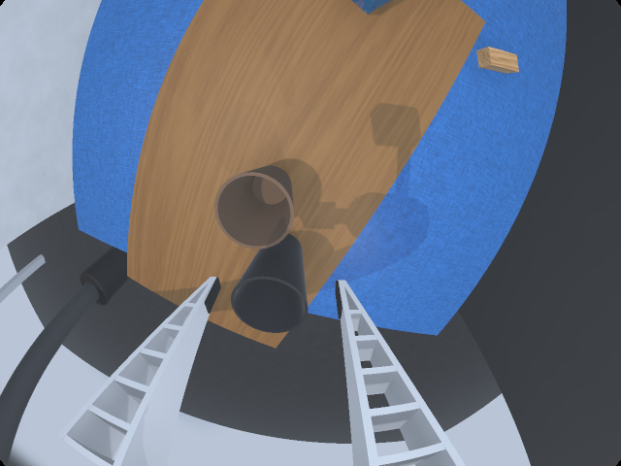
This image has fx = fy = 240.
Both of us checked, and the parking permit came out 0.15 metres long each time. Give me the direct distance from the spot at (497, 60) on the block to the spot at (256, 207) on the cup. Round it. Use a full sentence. The direct distance between the spot at (497, 60) on the block and the spot at (256, 207) on the cup works out to 0.35 metres.
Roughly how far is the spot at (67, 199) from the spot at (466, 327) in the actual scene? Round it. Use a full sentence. The distance from the spot at (67, 199) to the spot at (466, 327) is 2.55 metres.
